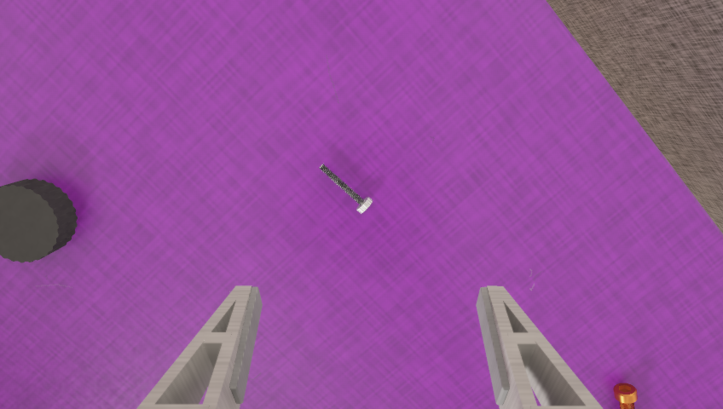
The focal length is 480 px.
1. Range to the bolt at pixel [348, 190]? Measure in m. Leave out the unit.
0.253
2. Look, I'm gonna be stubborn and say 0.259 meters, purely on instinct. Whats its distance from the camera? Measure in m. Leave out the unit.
0.253
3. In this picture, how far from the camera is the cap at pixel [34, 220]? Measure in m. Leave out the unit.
0.243
